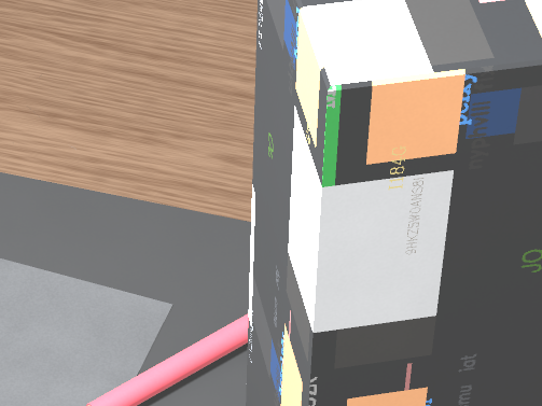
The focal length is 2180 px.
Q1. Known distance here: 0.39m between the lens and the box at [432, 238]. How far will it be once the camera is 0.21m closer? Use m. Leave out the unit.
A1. 0.18

